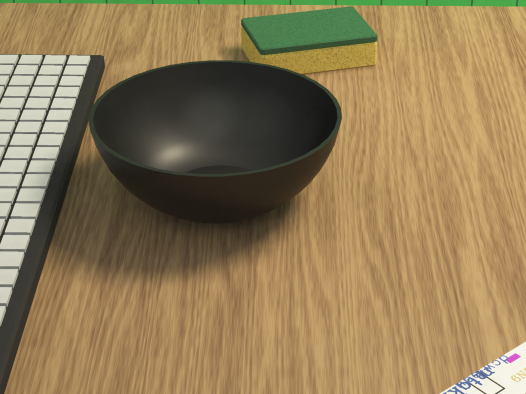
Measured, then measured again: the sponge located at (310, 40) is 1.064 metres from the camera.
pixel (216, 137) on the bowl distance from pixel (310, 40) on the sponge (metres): 0.158
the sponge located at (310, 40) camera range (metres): 1.064
